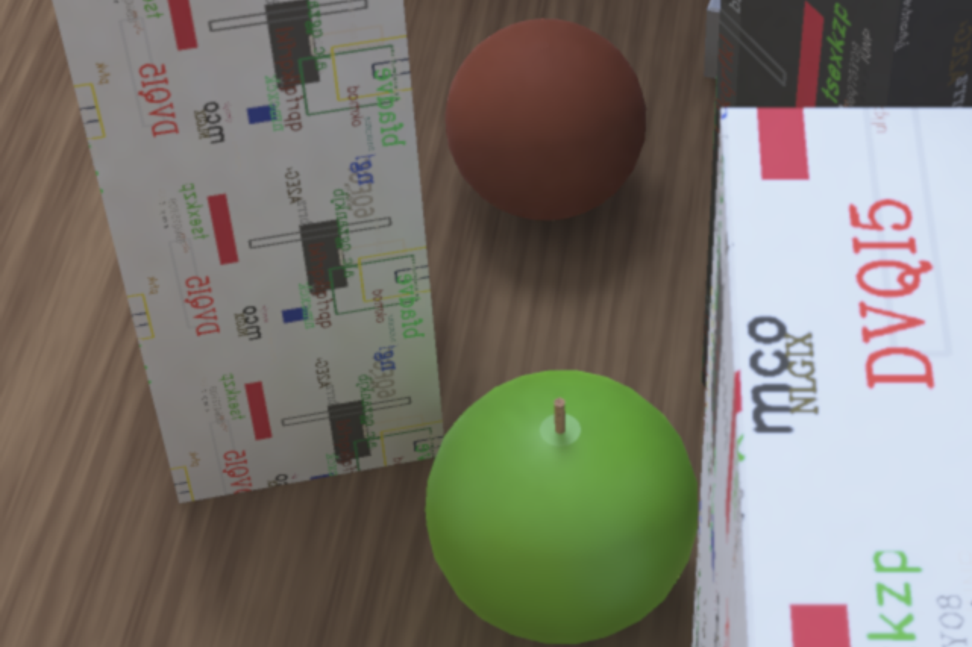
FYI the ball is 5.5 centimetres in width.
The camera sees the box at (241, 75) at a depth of 44.5 centimetres.
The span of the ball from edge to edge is 5.5 centimetres.
